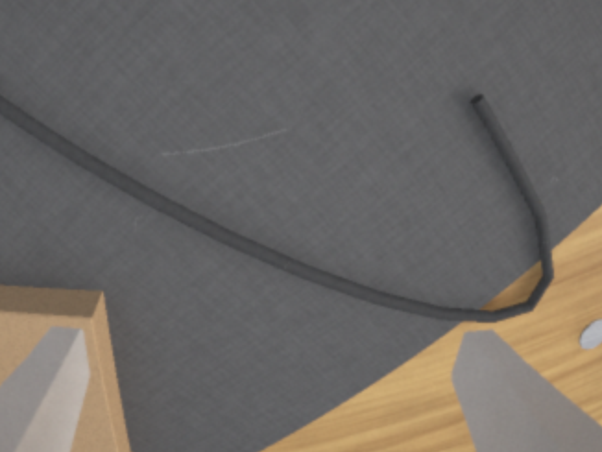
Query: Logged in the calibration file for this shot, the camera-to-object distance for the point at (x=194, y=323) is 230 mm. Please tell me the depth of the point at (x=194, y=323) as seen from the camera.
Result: 230 mm
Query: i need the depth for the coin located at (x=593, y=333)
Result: 263 mm
